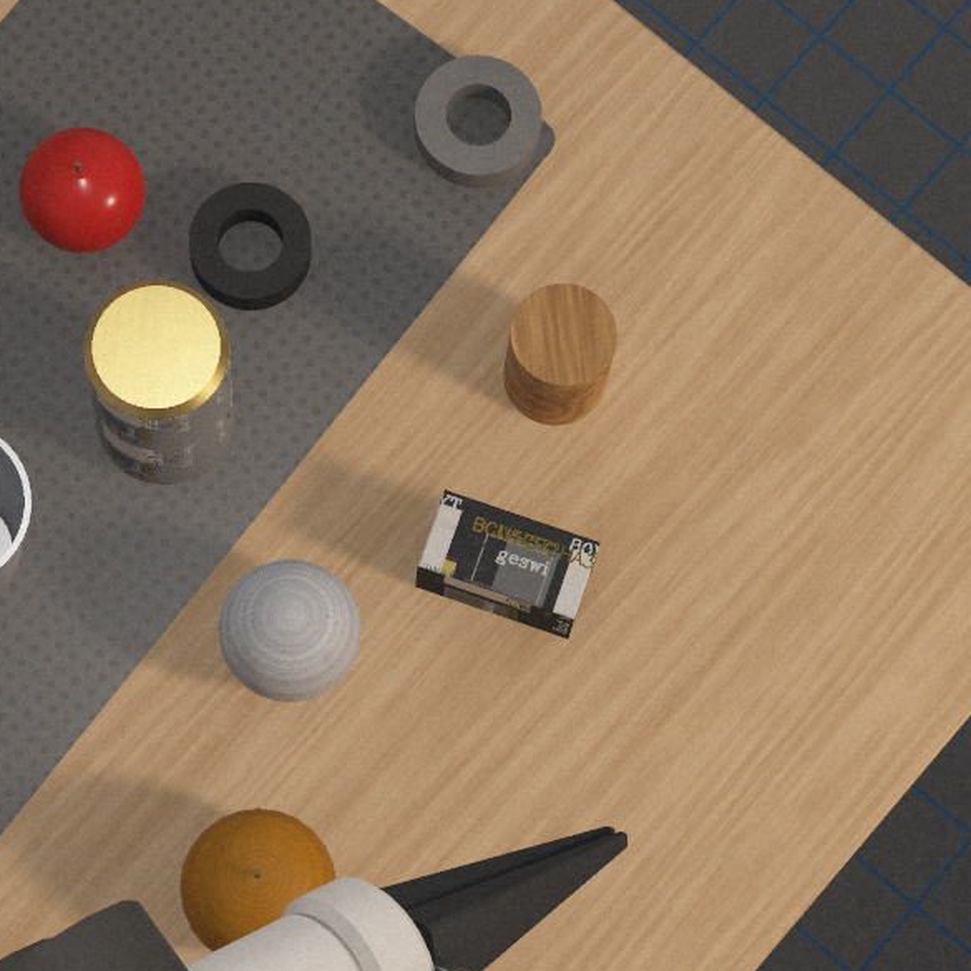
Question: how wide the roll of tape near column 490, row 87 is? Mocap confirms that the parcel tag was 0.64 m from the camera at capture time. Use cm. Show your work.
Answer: Distance ≈ 192.9 cm
Opposite edges: (415, 121), (540, 121)
Size in the image = 540 − 415 = 125 px
Focal length ≈ 3970 px
Real size = distance × size in the image / focal length = 192.9 × 125 / 3970 = 6.1 cm
